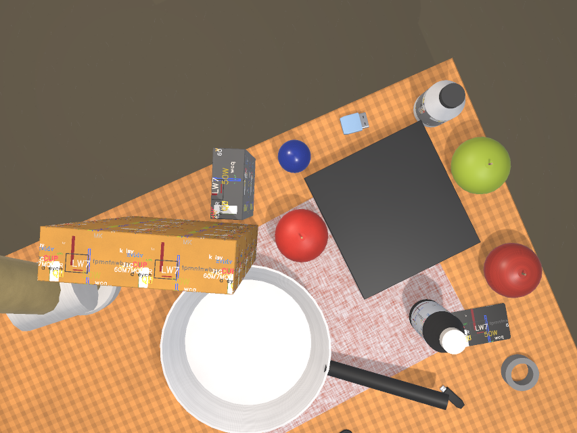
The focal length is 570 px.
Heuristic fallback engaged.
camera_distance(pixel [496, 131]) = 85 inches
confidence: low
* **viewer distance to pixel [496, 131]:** 69 inches.
